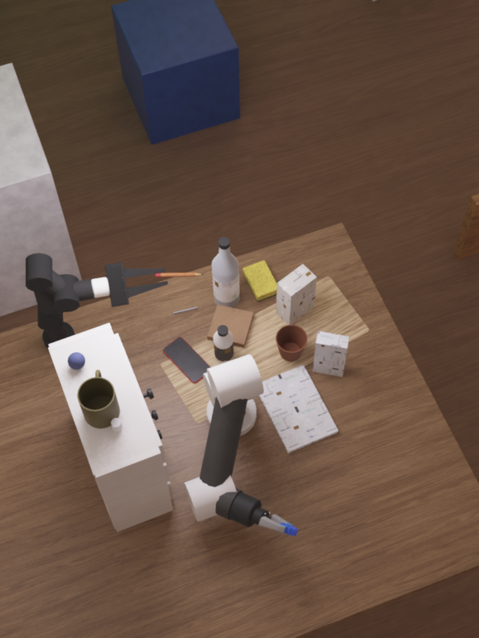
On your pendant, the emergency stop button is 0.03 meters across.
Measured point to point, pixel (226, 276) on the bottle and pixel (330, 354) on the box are 0.36 meters apart.
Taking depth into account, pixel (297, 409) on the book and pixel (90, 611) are 0.77 meters apart.
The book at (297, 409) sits 2.79 meters from the camera.
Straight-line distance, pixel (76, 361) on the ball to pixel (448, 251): 2.15 meters.
